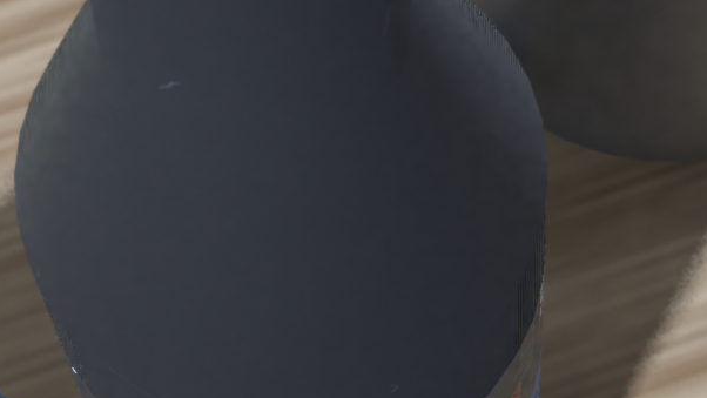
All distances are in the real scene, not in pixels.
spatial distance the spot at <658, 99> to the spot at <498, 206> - 14.5 cm.
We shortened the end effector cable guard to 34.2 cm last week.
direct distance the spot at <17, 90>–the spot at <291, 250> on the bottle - 19.8 cm.
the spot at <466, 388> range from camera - 33.6 cm.
